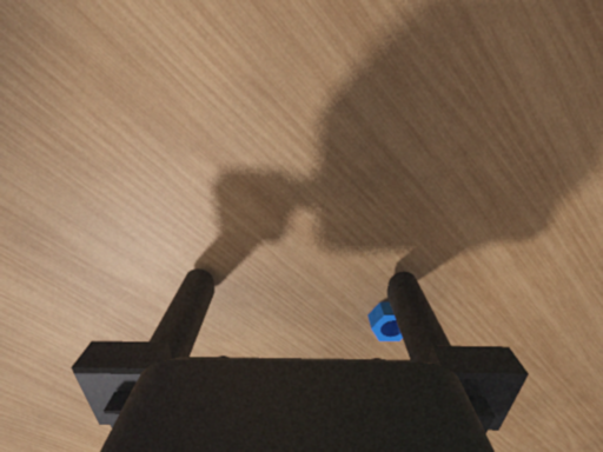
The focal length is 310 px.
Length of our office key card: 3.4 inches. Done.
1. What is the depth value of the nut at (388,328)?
5.6 inches
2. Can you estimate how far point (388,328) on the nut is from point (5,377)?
7.9 inches
